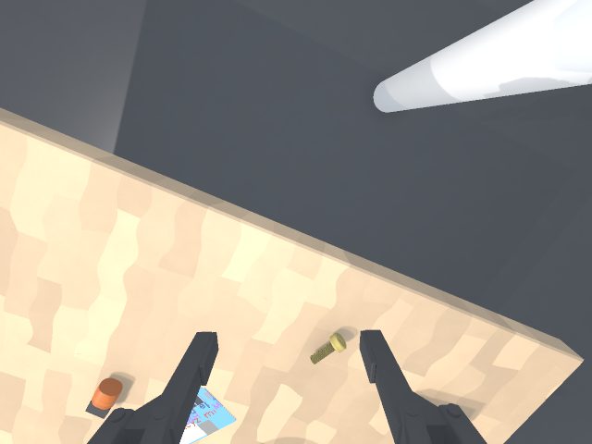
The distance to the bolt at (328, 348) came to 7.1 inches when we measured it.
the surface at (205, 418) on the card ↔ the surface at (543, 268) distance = 34.4 inches
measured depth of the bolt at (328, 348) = 7.1 inches
